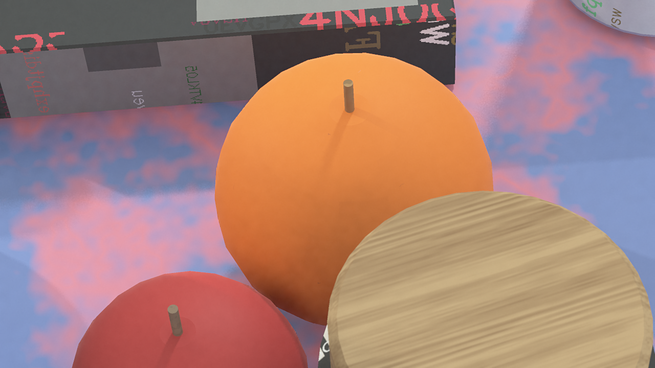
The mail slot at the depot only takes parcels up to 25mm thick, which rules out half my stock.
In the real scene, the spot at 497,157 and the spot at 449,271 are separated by 168mm, point to point.
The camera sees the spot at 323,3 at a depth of 510mm.
